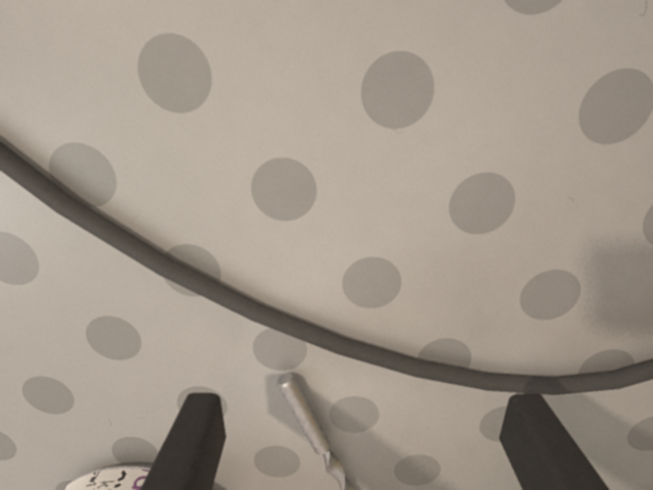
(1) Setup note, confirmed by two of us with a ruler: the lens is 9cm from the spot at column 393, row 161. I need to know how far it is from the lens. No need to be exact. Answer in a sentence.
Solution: The depth is 9cm.
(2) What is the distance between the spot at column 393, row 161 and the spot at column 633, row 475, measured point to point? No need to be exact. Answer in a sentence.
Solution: I get 13cm.
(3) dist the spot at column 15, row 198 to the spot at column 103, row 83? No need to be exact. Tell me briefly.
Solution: 4cm
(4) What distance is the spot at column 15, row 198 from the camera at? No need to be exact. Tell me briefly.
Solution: Depth: 10cm.
